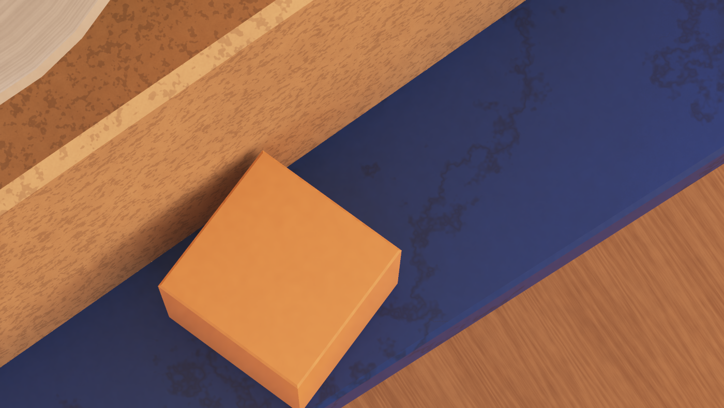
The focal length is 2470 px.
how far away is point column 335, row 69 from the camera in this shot 80.7 cm
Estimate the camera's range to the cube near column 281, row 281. 81.6 cm
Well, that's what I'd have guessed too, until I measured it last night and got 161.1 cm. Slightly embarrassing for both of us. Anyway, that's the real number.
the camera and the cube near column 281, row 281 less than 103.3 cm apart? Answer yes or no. no
